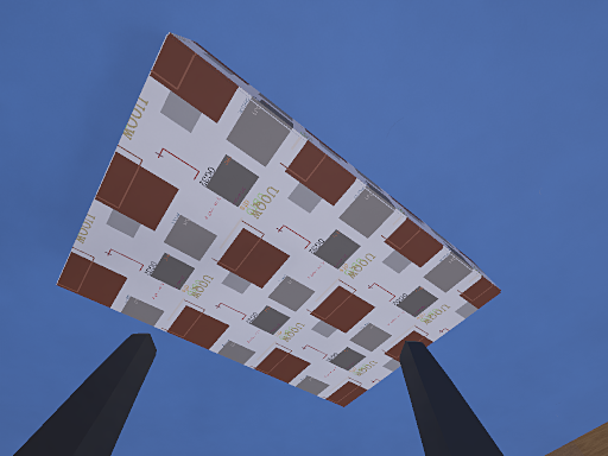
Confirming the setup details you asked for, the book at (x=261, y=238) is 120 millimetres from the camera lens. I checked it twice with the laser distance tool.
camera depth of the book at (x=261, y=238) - 120 millimetres
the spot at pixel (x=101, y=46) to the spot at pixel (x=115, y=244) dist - 78 millimetres
